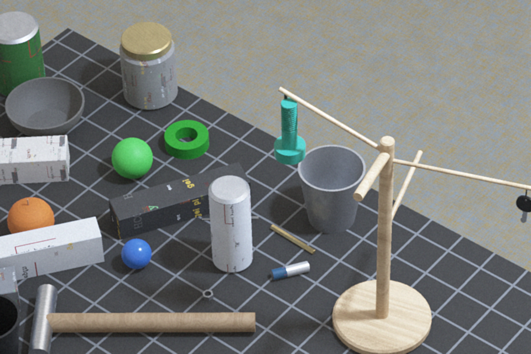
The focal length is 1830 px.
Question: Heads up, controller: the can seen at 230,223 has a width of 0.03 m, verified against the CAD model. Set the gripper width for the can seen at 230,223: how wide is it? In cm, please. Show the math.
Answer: Physical size = 3.0 cm (as stated)
Answer: 3.0 cm
